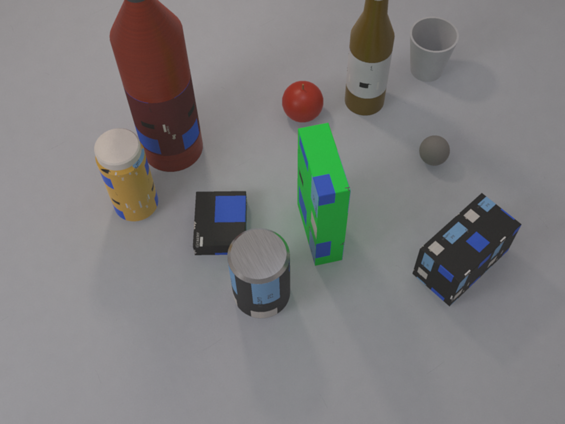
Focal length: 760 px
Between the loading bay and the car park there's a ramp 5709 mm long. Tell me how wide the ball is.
41 mm.

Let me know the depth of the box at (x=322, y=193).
855 mm.

